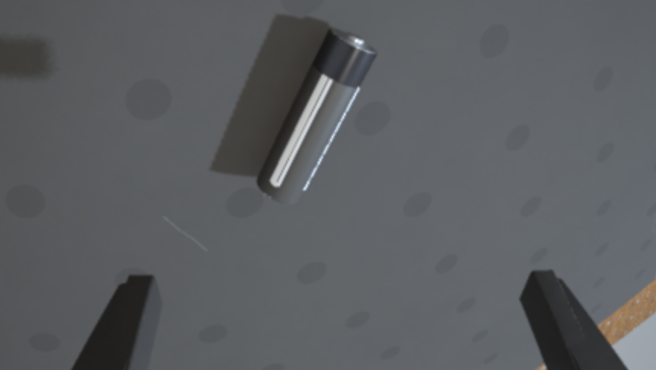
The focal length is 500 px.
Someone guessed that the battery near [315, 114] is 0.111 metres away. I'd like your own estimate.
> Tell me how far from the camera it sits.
about 0.13 metres
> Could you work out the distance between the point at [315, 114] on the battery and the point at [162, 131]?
about 0.042 metres
